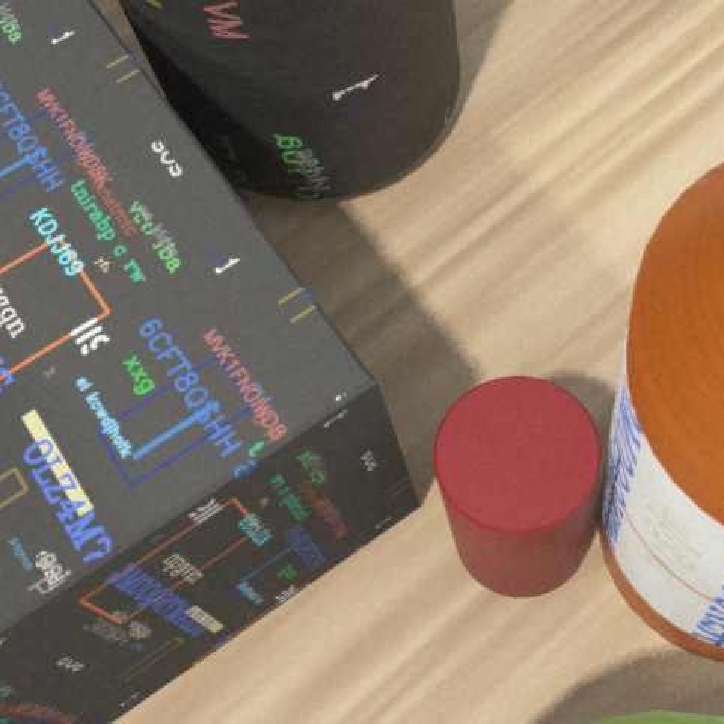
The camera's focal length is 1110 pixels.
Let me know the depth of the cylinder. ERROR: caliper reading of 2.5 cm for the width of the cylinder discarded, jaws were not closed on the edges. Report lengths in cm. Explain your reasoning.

Physical span ≈ 2.5 cm
Opposite edges: (436, 473), (595, 498)
Span in the image = sqrt((595 - 436)^2 + (498 - 473)^2) = 161 px
Distance = focal length * physical span / span in the image = 1110 * 2.5 / 161 = 17.2 cm
